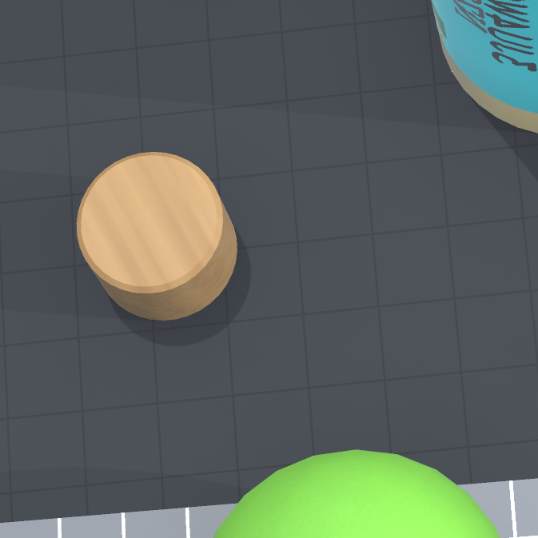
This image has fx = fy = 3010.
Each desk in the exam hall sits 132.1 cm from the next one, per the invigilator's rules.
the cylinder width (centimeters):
3.5
